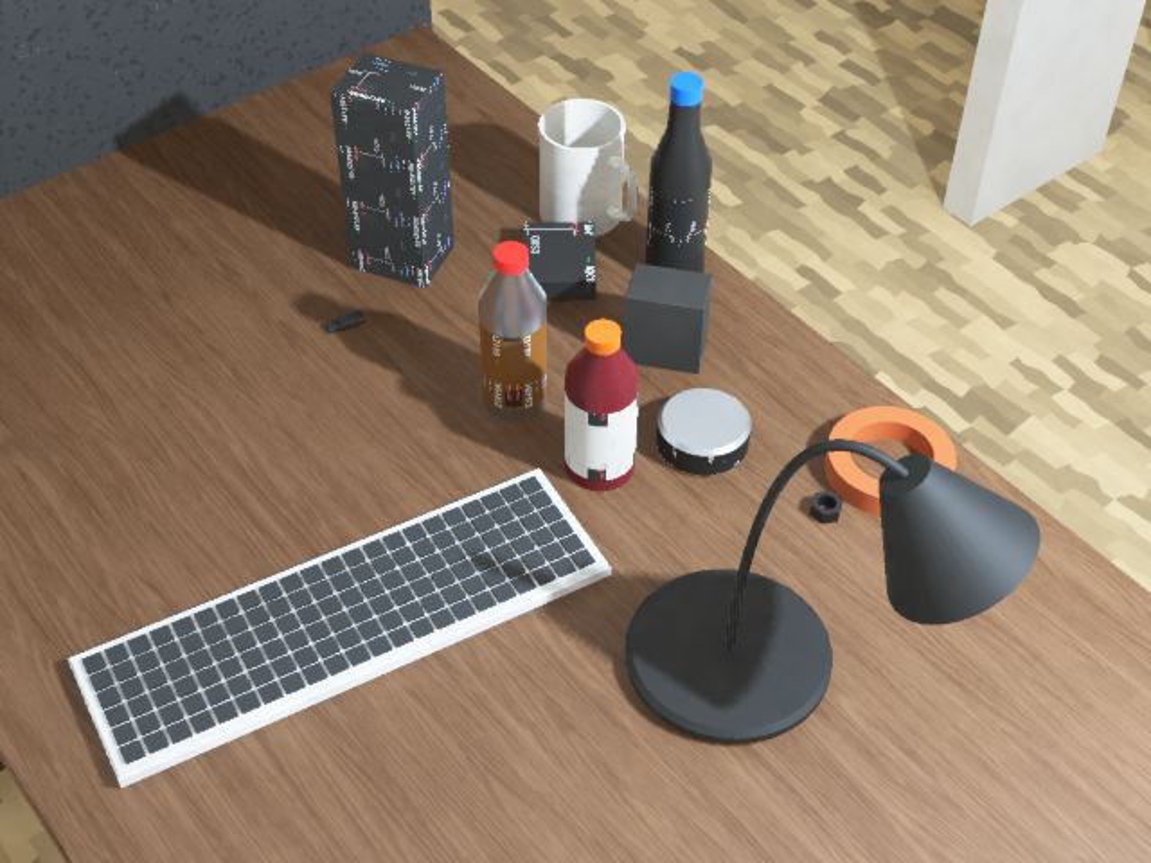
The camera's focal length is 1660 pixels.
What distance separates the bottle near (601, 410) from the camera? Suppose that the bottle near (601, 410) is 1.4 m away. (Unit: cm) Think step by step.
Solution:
Distance from the camera ≈ 140.0 cm, as given
There's nothing to calculate: the depth is 140.0 cm.
